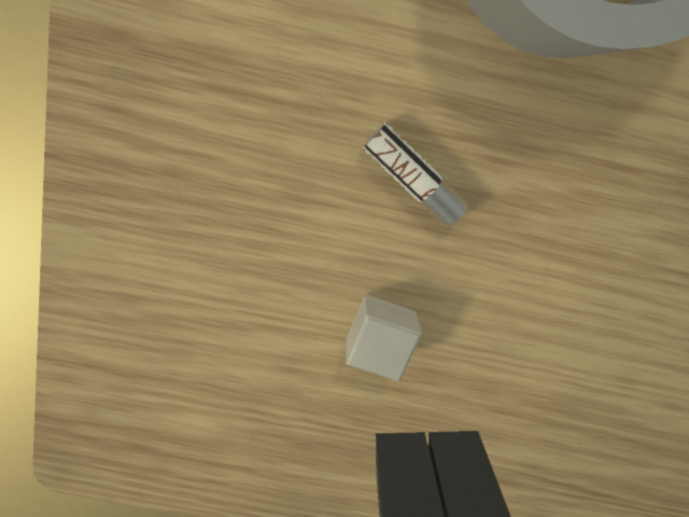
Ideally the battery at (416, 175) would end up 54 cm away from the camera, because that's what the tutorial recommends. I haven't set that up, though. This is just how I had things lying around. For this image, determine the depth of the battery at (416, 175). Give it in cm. 21
